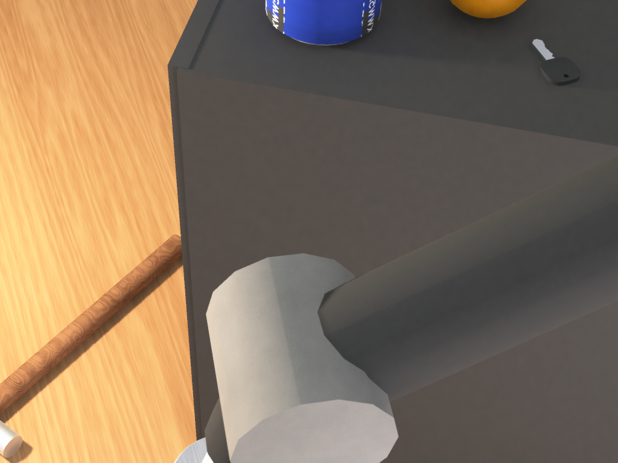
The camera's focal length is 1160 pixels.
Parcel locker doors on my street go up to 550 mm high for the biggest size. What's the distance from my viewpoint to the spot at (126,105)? about 1596 mm
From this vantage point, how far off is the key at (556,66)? about 844 mm
